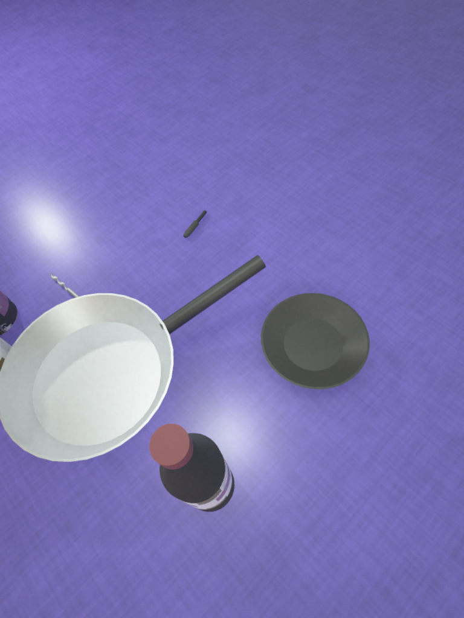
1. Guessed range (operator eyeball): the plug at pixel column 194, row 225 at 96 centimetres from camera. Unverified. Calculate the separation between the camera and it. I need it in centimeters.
Maybe 69.9 centimetres.
